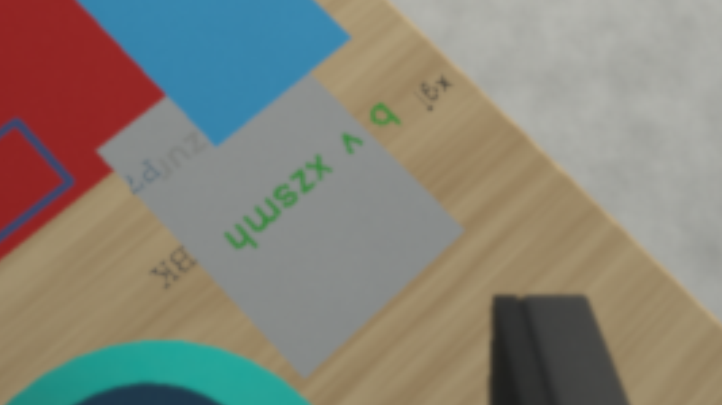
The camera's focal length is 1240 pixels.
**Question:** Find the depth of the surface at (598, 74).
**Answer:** About 1.377 metres from the camera.

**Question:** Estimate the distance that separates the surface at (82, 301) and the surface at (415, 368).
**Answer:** My estimate is 0.089 metres.

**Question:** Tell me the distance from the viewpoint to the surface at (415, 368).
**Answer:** The camera is 0.332 metres from the surface at (415, 368).

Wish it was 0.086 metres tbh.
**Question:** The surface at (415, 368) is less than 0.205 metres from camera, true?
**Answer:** No.

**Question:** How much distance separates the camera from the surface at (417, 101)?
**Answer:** Roughly 0.358 metres.

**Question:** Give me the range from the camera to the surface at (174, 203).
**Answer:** Its depth is about 0.338 metres.

